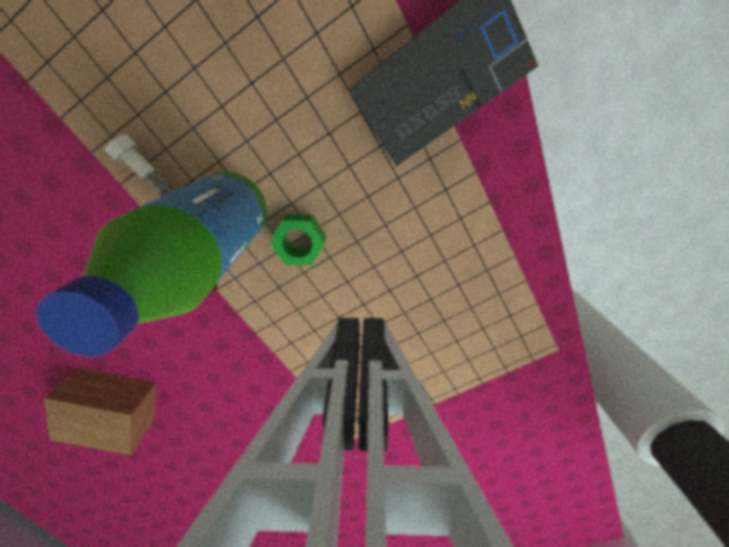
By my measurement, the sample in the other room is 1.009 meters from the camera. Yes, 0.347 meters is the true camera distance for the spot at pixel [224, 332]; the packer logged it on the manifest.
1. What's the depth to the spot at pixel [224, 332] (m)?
0.347 meters
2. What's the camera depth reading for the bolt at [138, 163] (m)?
0.261 meters
